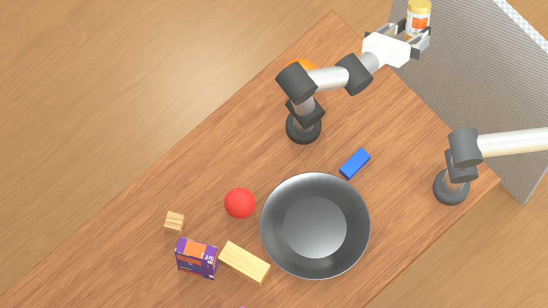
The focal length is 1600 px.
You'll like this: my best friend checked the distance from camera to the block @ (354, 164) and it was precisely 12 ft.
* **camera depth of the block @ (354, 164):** 12 ft
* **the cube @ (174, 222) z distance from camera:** 12 ft
